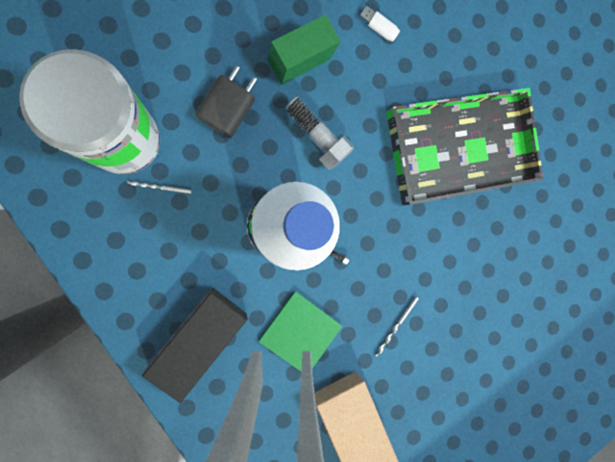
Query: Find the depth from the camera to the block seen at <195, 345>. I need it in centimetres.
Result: 36 centimeters
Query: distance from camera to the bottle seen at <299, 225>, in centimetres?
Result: 24 centimeters
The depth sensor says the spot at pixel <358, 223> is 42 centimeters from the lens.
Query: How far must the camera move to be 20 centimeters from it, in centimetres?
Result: 22 centimeters
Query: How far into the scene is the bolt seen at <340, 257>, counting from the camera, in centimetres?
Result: 41 centimeters
